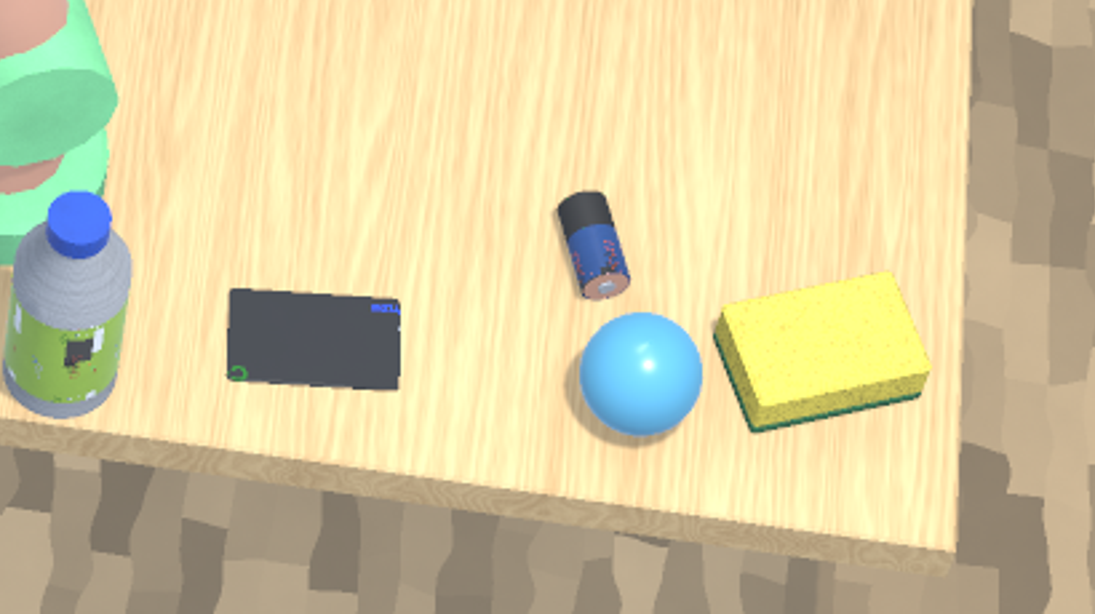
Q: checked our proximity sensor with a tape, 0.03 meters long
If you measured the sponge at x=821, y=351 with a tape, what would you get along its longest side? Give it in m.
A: 0.1
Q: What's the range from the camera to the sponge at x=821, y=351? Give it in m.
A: 2.44
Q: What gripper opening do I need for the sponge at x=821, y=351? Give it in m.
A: 0.06
